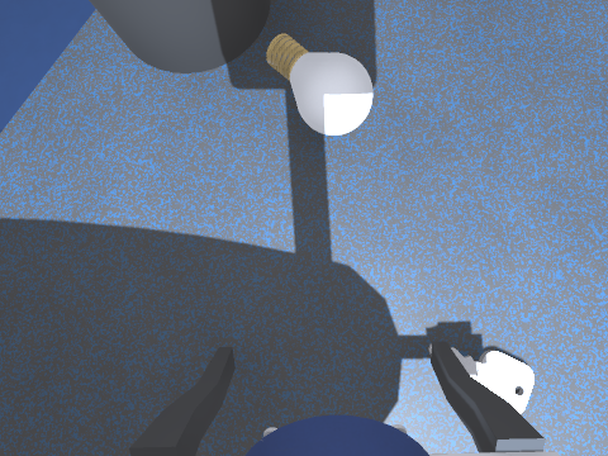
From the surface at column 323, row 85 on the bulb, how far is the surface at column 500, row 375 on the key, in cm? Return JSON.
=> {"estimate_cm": 14.8}
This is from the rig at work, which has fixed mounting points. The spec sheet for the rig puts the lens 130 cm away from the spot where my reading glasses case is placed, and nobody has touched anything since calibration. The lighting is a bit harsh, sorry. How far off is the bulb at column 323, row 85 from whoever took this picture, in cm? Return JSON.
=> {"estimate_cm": 14.6}
